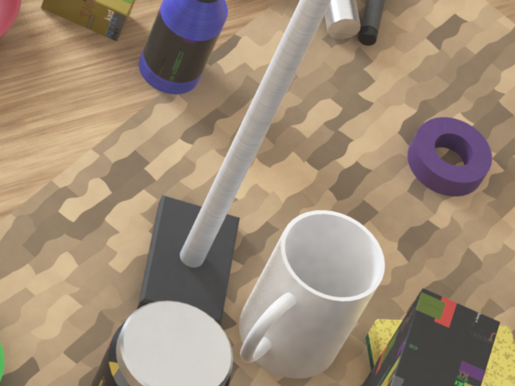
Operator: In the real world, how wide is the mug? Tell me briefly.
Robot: Looks like 0.08 m.
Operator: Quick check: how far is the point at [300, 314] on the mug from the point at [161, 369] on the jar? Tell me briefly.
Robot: I'd say 0.14 m.
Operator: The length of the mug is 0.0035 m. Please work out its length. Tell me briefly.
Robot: That 0.0035 m doesn't fit this picture. I'd estimate 0.13 m.
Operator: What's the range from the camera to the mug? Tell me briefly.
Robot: I'd estimate 1.78 m.
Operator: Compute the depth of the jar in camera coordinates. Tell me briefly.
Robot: It's roughly 1.69 m from the lens.
